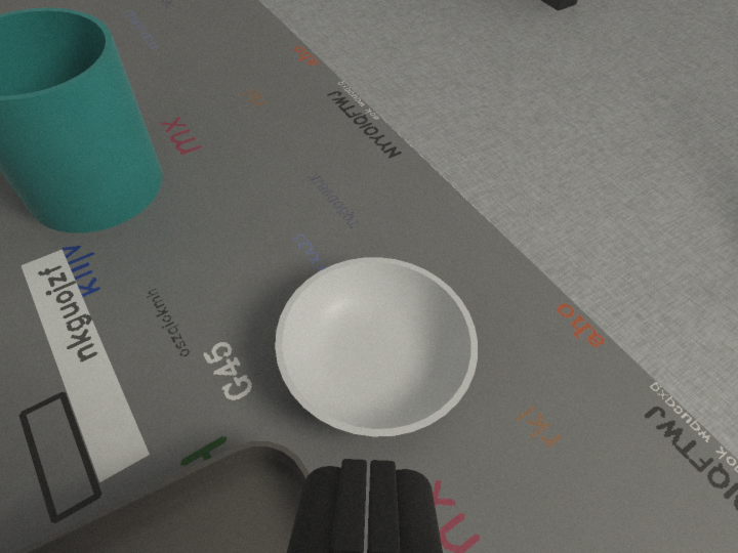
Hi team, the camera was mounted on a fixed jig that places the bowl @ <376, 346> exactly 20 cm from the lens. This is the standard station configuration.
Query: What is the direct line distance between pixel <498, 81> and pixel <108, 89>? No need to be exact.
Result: 129 cm
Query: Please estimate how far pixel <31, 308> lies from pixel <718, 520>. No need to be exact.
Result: 26 cm
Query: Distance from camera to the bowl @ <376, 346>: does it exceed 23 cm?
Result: no
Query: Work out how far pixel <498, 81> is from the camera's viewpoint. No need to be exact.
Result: 134 cm
